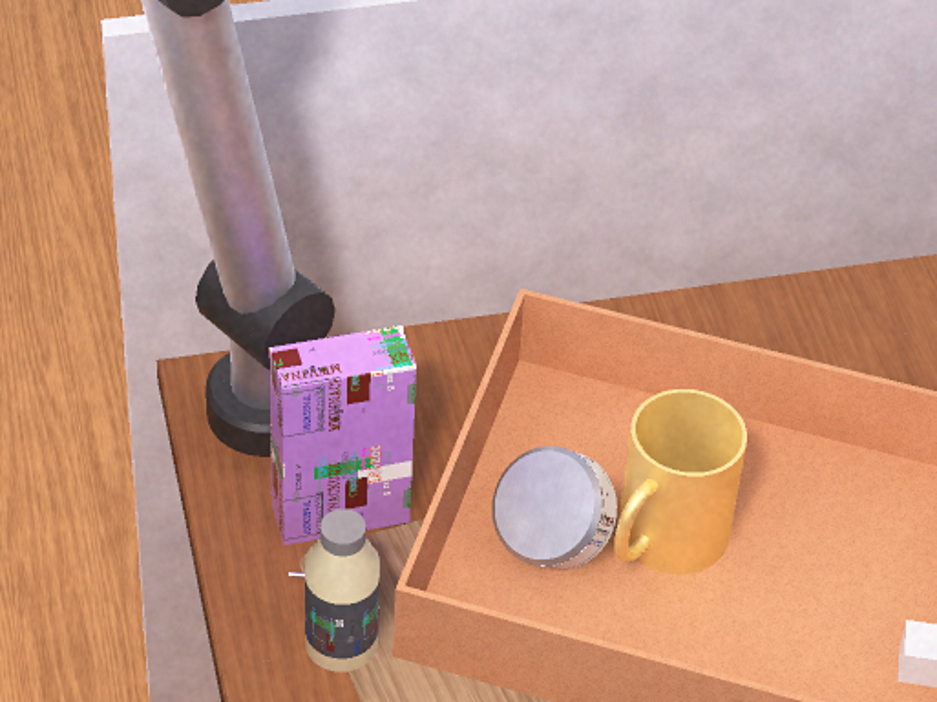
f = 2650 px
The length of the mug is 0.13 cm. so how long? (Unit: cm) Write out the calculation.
0.13 cm can't be right, so I'll go by the picture.
Depth ≈ 187.4 cm
Edge pixels: (664, 571), (696, 392)
Size in the image = sqrt((696 - 664)^2 + (571 - 392)^2) = 182 px
Physical size = depth * size in the image / focal length = 187.4 * 182 / 2650 = 12.9 cm
